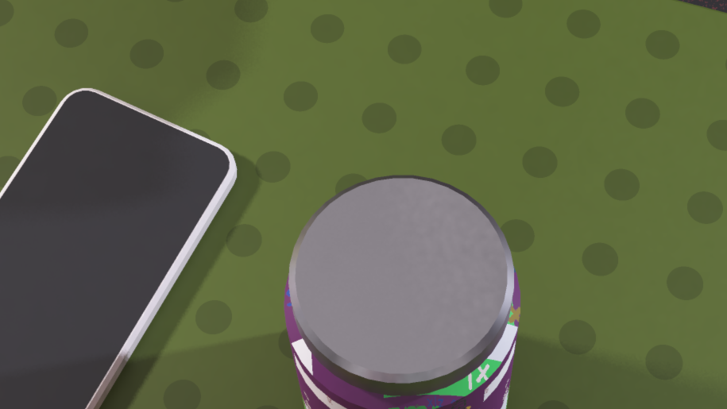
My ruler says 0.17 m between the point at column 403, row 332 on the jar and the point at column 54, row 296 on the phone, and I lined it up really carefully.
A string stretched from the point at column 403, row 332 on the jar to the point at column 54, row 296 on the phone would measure 0.17 m.
